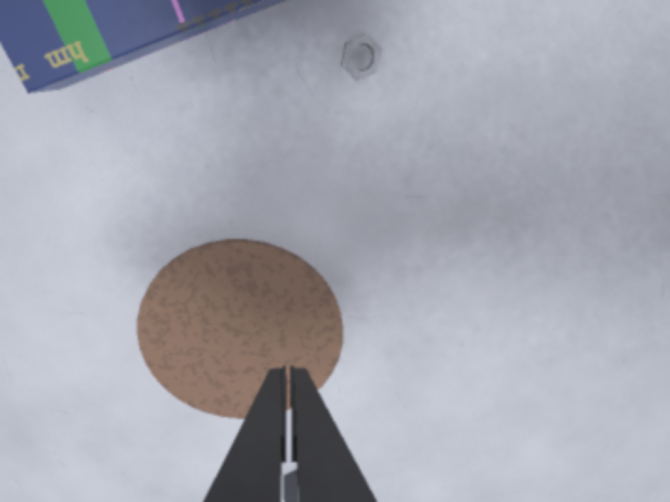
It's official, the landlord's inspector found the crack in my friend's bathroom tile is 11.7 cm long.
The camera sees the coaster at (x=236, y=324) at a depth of 21.2 cm.
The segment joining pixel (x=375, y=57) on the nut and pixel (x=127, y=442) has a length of 22 cm.
